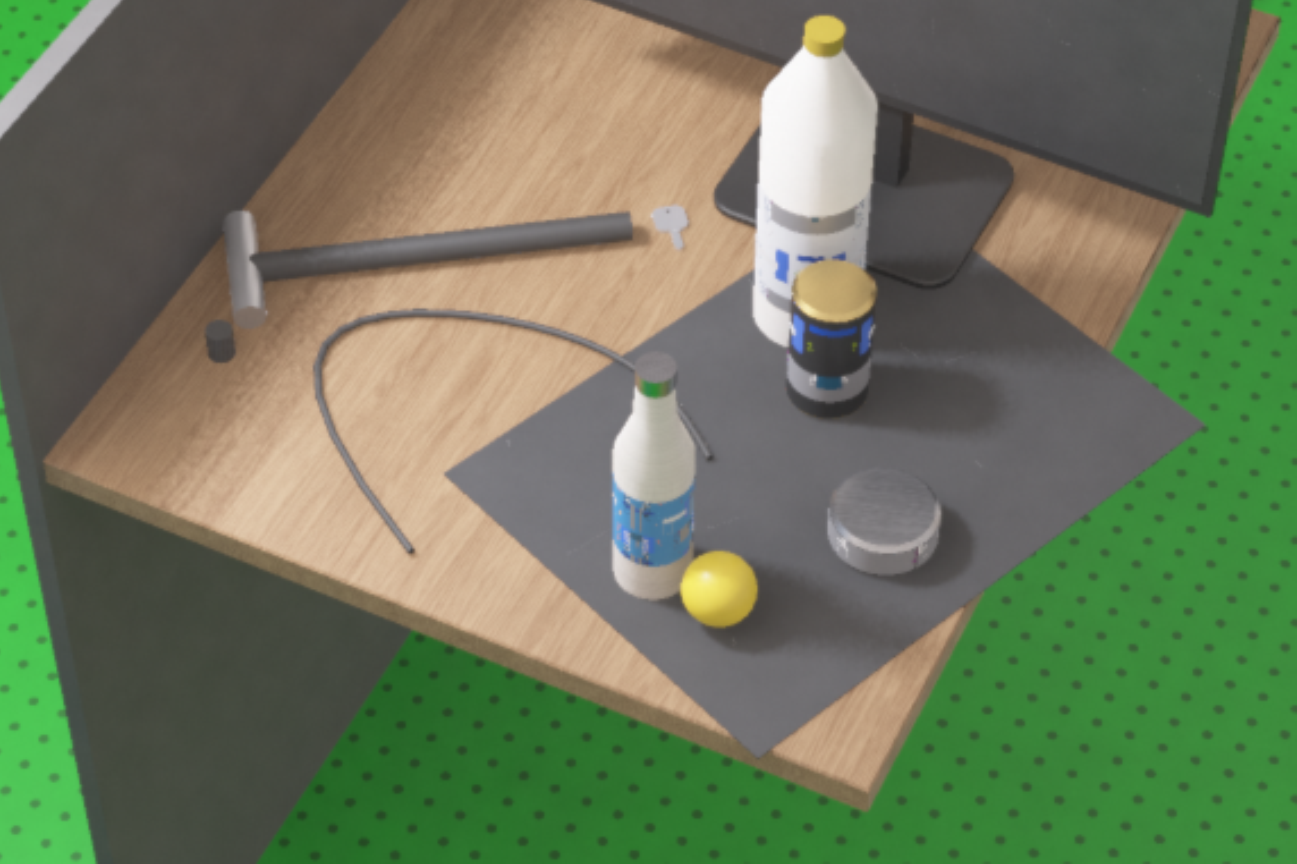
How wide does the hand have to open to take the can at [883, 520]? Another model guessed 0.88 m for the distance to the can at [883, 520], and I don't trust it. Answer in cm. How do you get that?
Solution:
Distance ≈ 256.2 cm
Edge pixels: (828, 521), (939, 521)
Size in the image = 939 - 828 = 111 px
Focal length ≈ 3360 px
True size = distance × size in the image / focal length = 256.2 × 111 / 3360 = 8.5 cm
